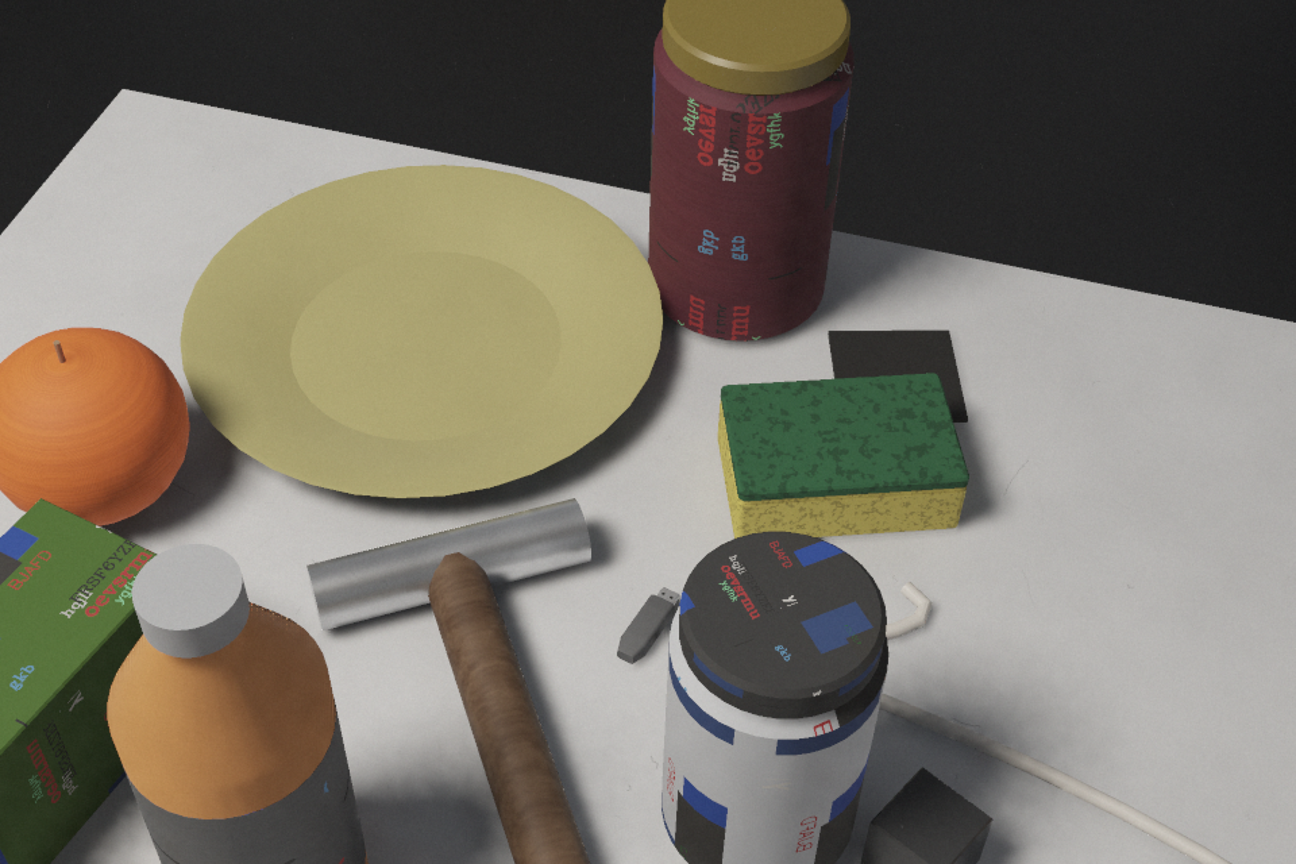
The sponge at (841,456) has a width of 7 cm.
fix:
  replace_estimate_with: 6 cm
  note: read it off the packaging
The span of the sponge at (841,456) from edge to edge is 6 cm.
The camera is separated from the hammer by 56 cm.
